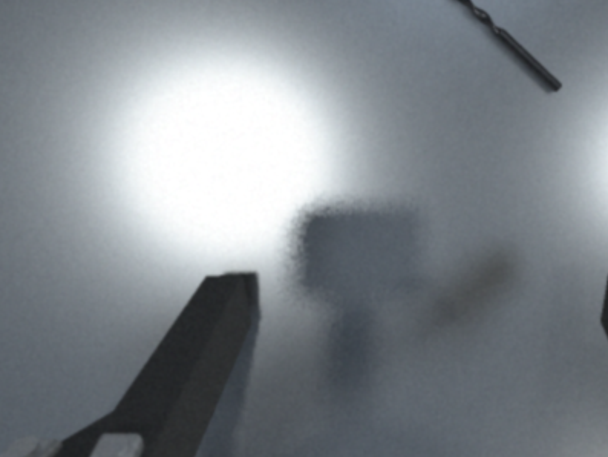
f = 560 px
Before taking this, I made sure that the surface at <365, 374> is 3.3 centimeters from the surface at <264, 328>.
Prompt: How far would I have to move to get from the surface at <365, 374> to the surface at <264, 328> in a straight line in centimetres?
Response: From what you told me, 3.3 centimeters.

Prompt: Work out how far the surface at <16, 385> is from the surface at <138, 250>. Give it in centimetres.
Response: Straight line: 4.6 centimeters.

